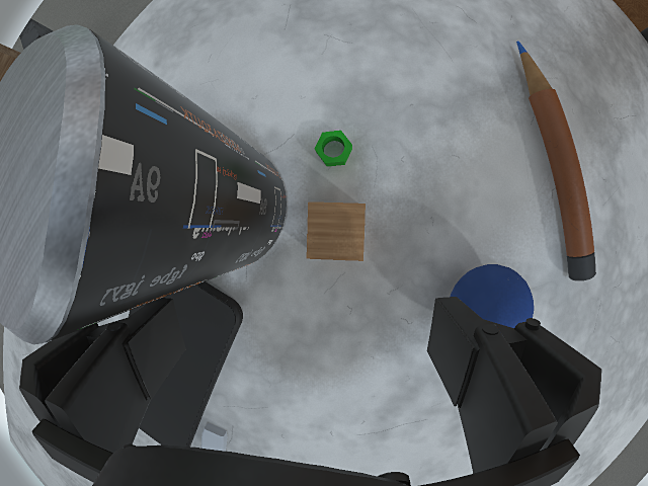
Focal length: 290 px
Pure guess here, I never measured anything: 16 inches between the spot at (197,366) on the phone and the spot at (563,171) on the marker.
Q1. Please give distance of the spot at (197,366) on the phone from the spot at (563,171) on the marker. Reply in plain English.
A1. Estimated: 9.3 inches.

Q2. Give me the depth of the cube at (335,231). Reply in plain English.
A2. 4.7 inches or so.

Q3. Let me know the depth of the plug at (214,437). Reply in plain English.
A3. It's 6 inches away.

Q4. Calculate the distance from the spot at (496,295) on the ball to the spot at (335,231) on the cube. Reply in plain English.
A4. ~2.9 inches

